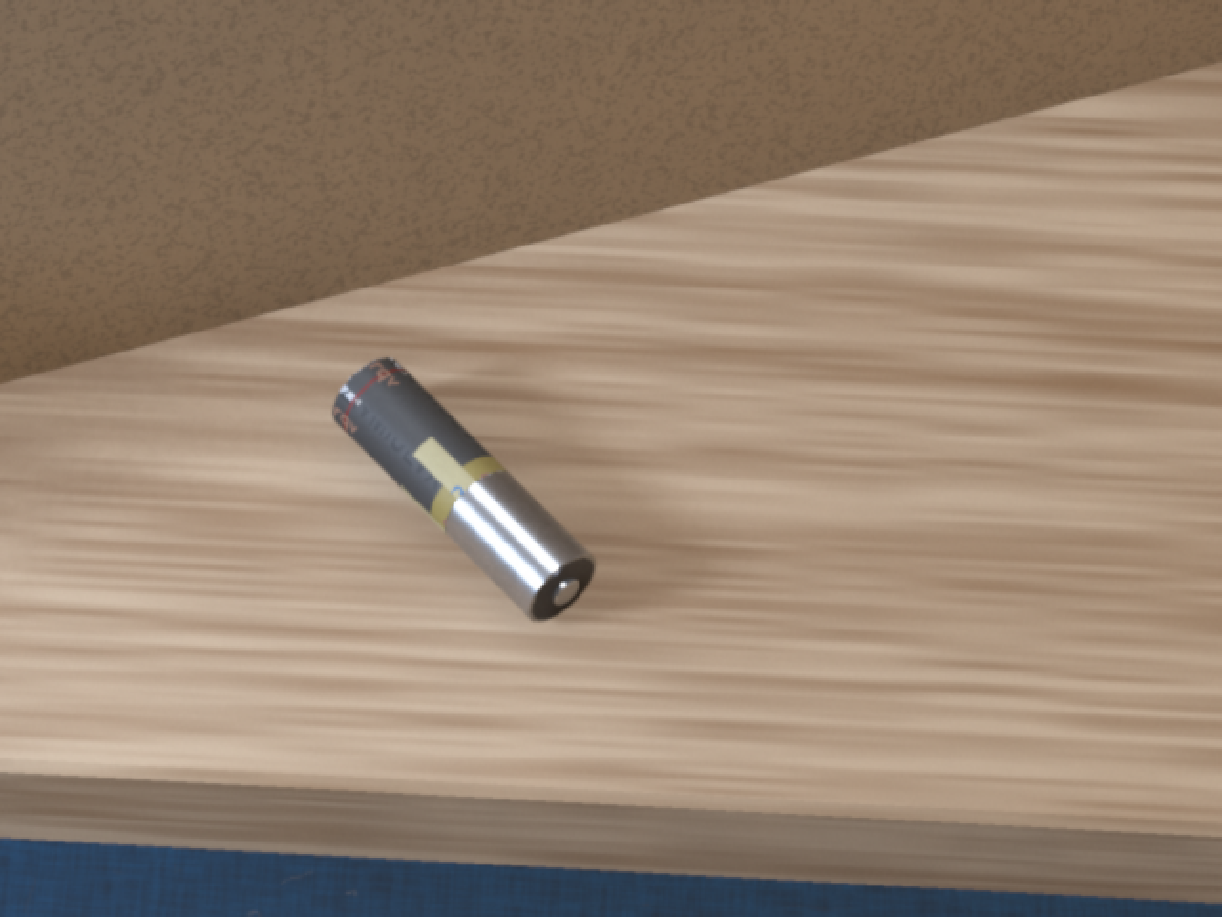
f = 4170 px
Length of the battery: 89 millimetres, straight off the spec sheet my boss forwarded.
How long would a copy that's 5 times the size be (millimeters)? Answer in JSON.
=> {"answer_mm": 445}
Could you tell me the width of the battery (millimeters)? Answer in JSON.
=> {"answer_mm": 23}
